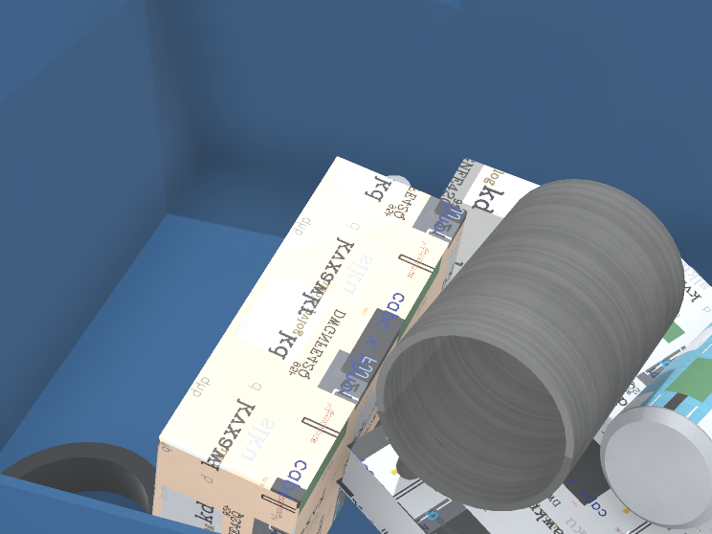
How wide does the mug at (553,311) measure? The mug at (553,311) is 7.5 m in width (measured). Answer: Roughly 7.5 cm. The 7.5 m figure must have the wrong number or unit.
